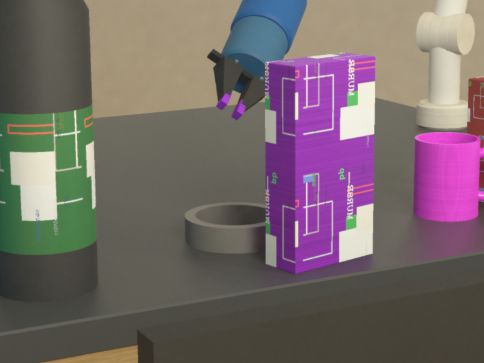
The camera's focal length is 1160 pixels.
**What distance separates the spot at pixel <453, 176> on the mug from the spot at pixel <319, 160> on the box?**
approximately 8.5 inches

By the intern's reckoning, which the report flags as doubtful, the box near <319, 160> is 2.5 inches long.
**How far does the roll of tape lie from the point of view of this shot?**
approximately 41.9 inches

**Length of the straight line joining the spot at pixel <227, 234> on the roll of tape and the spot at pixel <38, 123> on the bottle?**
approximately 9.3 inches

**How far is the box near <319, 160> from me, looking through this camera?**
approximately 39.4 inches

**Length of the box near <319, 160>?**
approximately 7.3 inches

